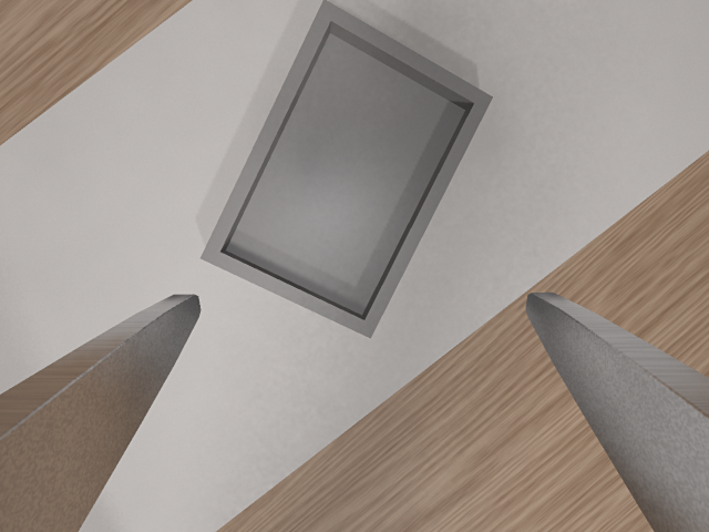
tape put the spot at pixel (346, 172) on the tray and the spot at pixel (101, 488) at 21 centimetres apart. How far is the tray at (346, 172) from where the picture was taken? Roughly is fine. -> 25 centimetres
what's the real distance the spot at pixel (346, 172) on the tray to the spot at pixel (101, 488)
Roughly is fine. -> 21 centimetres
